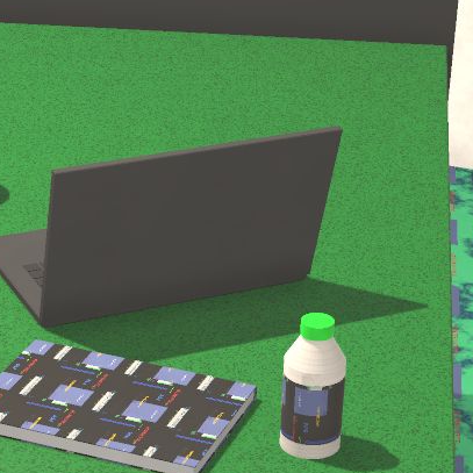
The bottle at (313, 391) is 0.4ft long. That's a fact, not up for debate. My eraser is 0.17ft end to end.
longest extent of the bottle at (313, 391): 0.4ft.
